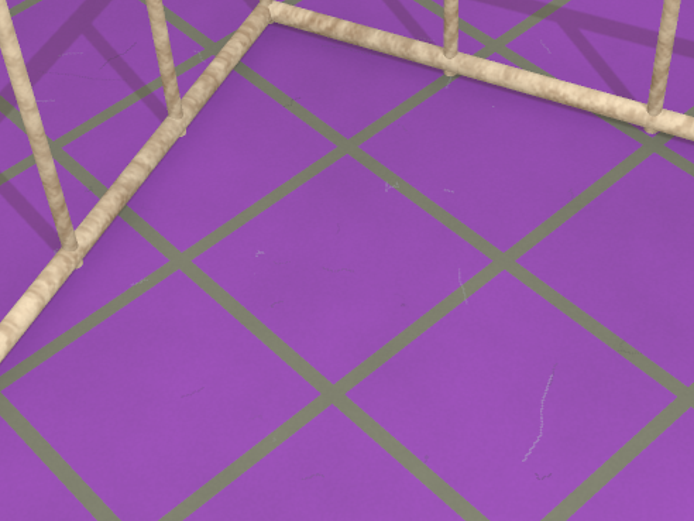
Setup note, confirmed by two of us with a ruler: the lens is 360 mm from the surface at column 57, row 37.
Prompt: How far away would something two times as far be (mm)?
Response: 720 mm

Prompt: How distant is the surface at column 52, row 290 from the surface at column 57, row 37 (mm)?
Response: 90 mm

